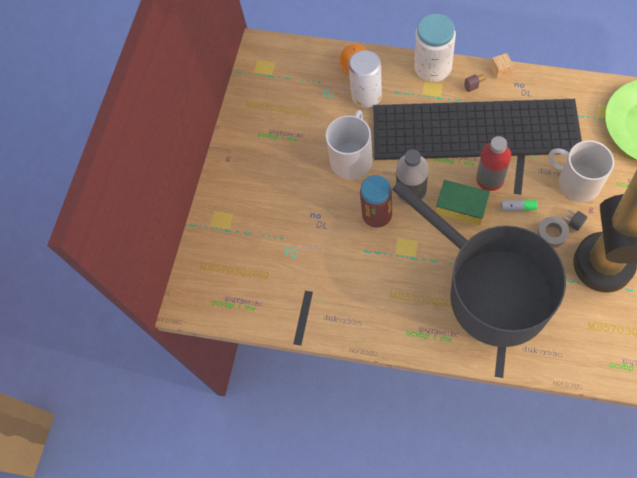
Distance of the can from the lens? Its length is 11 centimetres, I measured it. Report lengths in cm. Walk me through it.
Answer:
Physical size ≈ 11.0 cm (as stated)
Opposite edges: (363, 50), (367, 107)
Size in the image = sqrt((367 - 363)^2 + (107 - 50)^2) = 57 px
Focal length ≈ 740 px
Depth = focal length * physical size / size in the image = 740 * 11.0 / 57 = 142.8 cm
